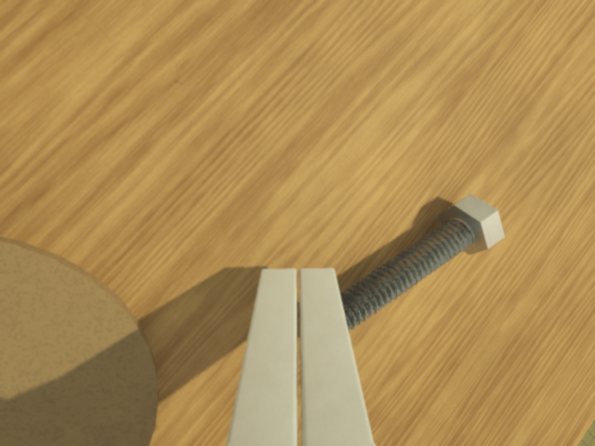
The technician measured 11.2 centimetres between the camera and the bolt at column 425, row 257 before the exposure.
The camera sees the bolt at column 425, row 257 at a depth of 11.2 centimetres.
